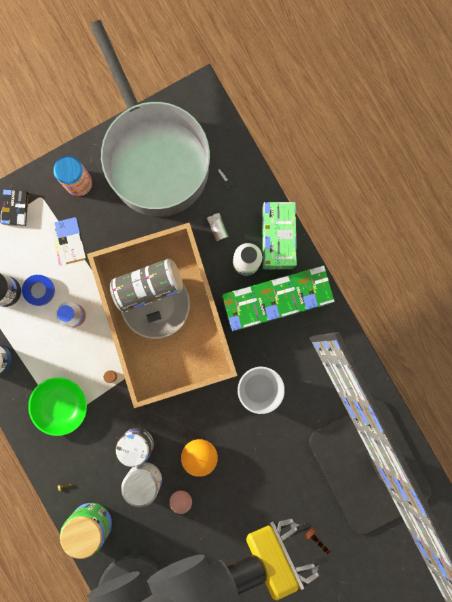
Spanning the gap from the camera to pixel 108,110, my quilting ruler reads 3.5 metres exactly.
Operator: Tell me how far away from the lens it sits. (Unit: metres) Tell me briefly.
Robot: From what you told me, 3.5 metres.
